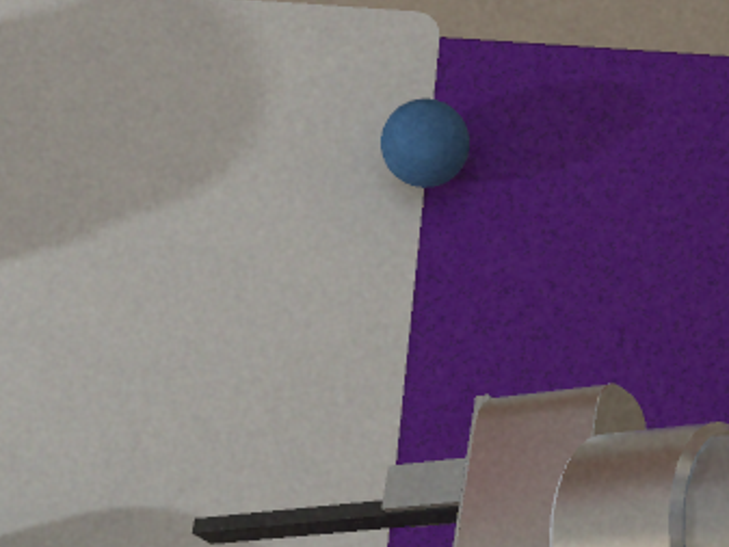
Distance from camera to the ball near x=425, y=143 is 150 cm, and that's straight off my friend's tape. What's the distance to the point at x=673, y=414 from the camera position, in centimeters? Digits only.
149.1
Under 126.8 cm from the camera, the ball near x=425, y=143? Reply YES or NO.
NO.
